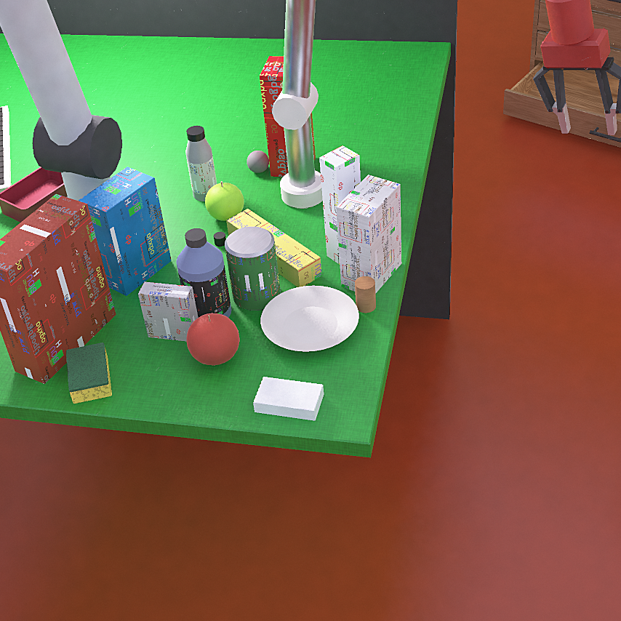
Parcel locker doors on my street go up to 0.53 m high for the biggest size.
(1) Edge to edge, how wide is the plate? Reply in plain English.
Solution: The span of the plate from edge to edge is 0.14 m.
